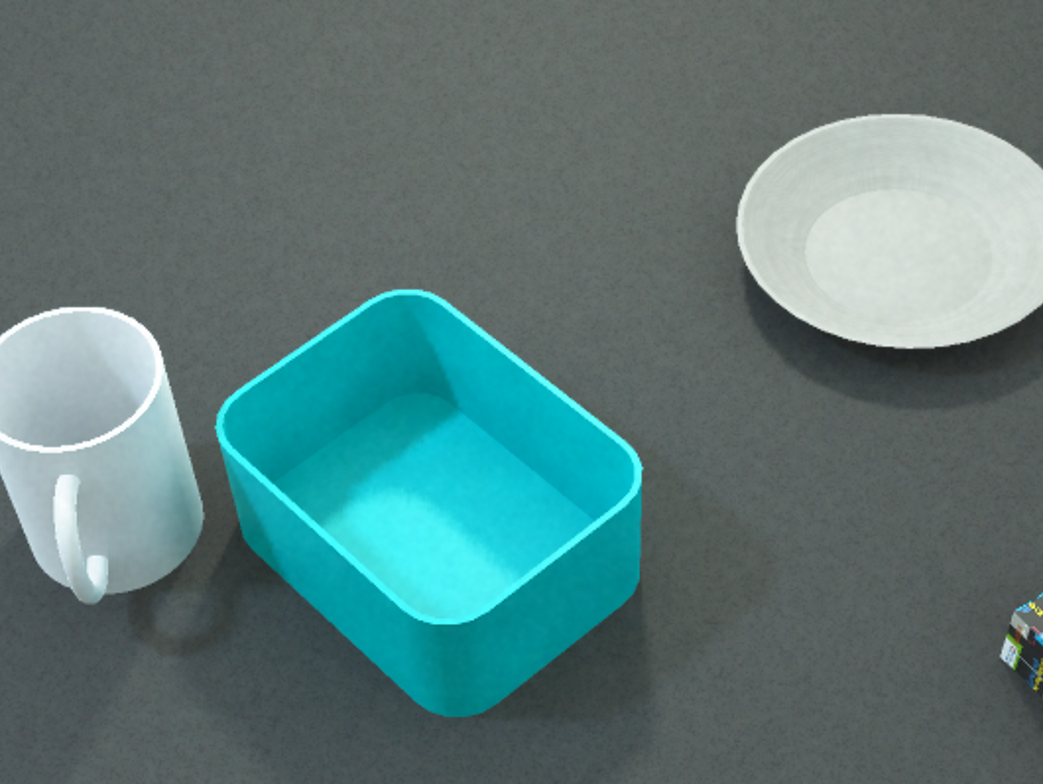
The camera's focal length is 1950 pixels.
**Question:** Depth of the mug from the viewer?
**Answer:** Its depth is about 0.902 m.

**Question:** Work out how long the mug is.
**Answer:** About 0.14 m.

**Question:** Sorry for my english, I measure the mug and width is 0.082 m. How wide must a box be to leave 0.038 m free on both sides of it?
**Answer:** It works out to 0.158 m.

